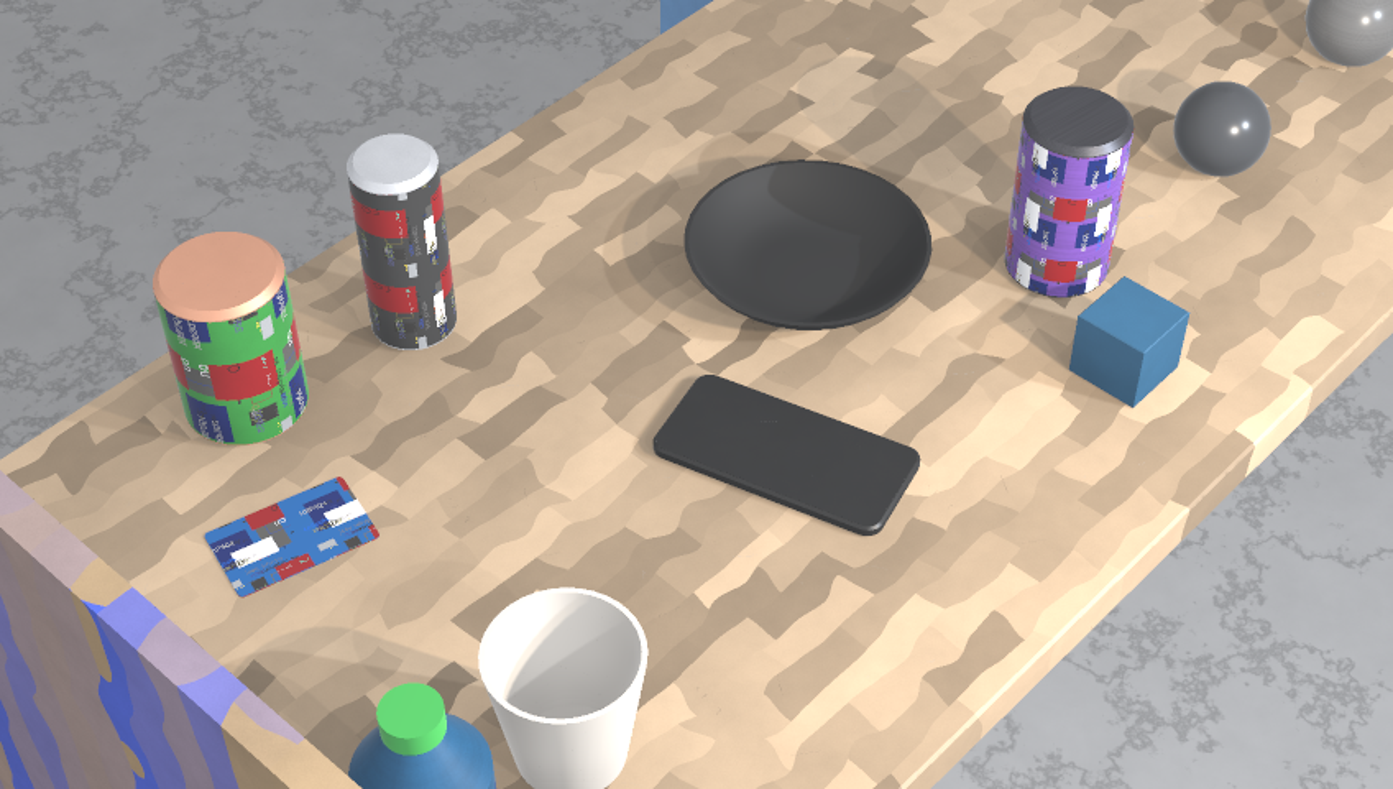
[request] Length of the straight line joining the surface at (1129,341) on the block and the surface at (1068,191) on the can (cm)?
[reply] about 9.9 cm
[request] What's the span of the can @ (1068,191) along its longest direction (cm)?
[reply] about 13.2 cm
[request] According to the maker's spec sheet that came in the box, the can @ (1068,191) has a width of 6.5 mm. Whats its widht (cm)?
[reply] Roughly 6.5 cm. The 6.5 mm figure must have the wrong number or unit.
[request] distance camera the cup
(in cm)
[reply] about 112.7 cm
